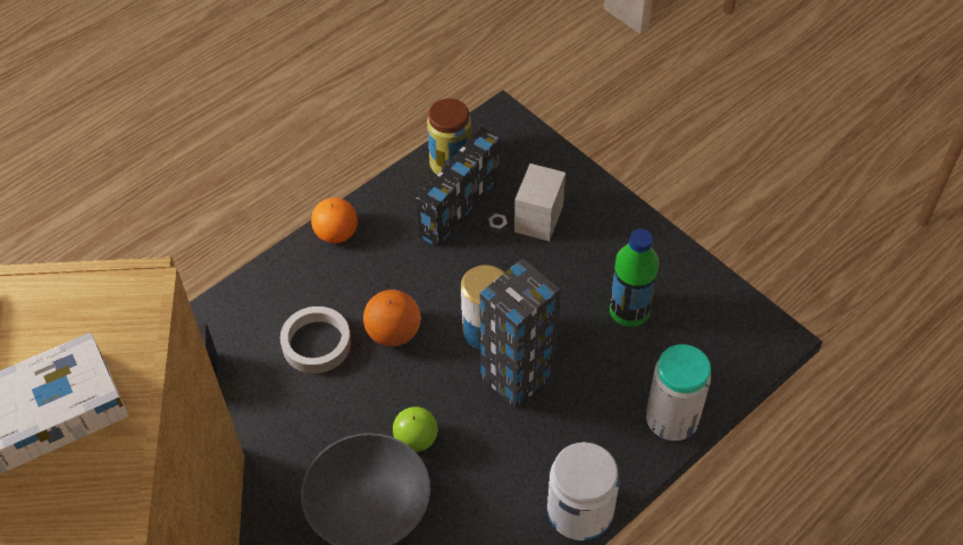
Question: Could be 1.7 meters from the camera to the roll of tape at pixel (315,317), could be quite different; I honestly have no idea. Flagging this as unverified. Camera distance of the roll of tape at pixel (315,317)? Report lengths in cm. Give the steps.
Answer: True size ≈ 9.7 cm
Endpoints: (281, 340), (350, 340)
Apparent size = 350 − 281 = 69 px
Focal length ≈ 1250 px
Depth = focal length × true size / apparent size = 1250 × 9.7 / 69 = 175.7 cm
